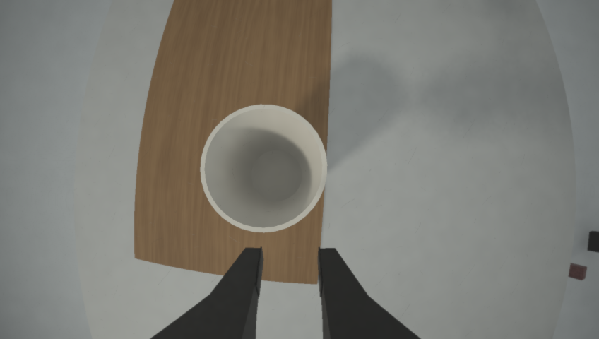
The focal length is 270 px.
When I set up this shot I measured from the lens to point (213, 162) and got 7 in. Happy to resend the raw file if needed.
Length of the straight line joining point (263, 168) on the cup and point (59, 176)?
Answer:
Around 67 in.
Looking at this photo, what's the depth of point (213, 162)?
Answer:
7 in.
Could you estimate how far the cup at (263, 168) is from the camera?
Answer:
Around 10 in.
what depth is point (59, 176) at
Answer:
Around 46 in.
